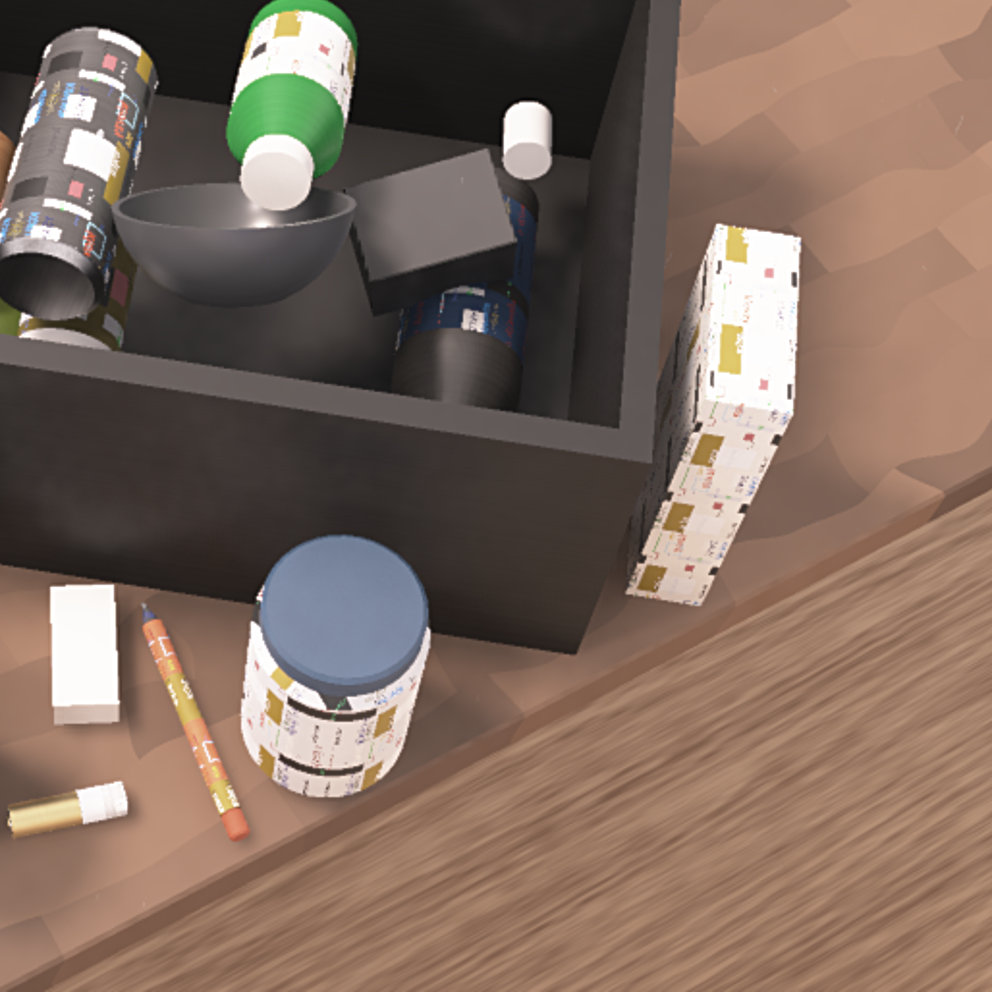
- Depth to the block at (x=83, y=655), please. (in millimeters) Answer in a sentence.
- I'd say 985mm.
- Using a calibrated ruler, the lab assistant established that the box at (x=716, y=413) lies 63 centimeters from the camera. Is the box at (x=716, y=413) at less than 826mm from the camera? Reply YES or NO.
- YES
